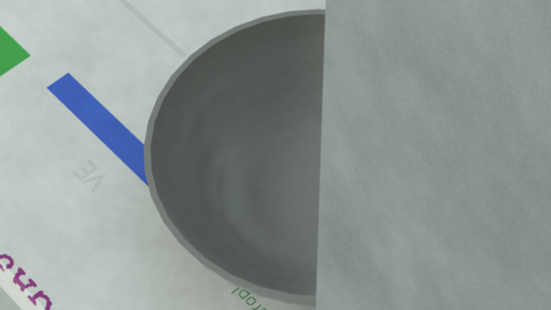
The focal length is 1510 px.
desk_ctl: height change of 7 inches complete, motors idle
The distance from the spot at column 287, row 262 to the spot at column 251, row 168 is 2.1 inches.
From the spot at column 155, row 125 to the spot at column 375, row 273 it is 8 inches.
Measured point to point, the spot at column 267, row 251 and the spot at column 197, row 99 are 3.2 inches apart.
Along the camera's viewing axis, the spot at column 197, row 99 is 27.7 inches out.
